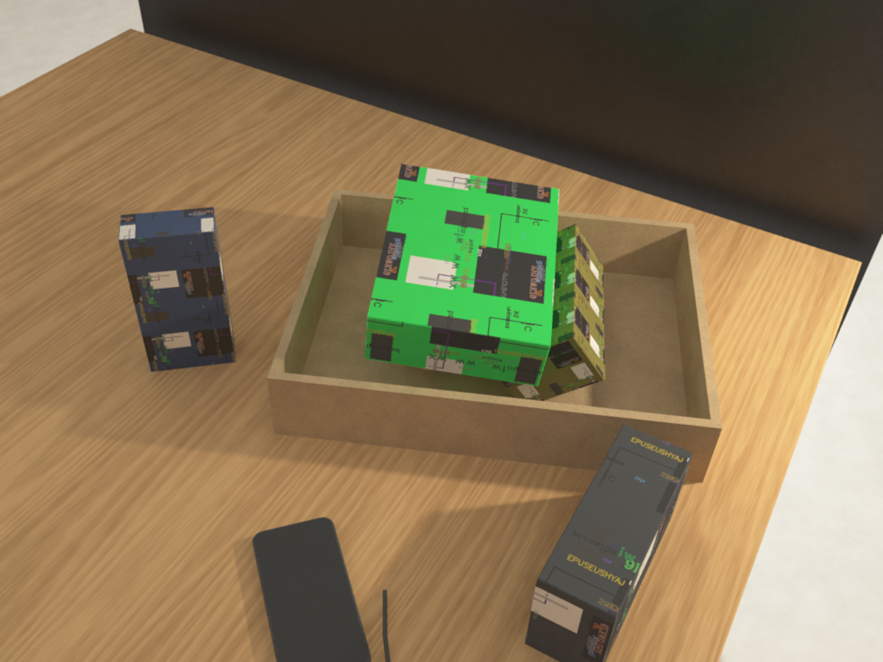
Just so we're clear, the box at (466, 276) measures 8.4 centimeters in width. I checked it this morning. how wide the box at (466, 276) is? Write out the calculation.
Physical size ≈ 8.4 cm (given)
No estimate is needed, so the answer is 8.4 cm.
